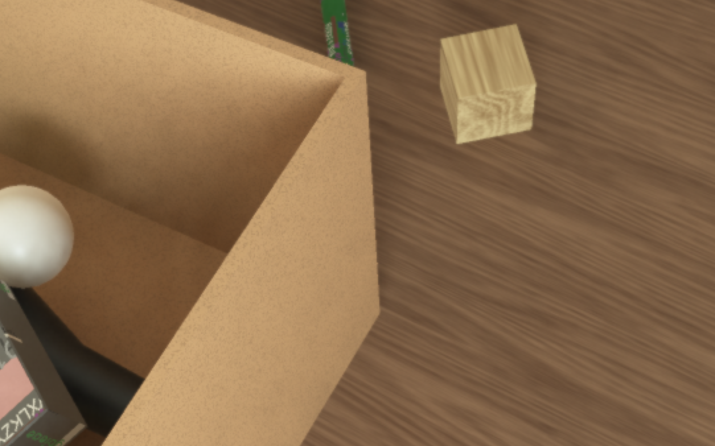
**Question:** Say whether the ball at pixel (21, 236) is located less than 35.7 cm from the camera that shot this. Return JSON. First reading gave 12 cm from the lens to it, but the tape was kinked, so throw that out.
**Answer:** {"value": false}

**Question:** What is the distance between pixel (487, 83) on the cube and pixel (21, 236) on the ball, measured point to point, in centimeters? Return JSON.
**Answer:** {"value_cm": 22.4}

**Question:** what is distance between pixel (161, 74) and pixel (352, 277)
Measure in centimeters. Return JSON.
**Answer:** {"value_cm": 11.1}

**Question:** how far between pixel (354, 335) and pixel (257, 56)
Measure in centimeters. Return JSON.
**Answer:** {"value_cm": 15.4}

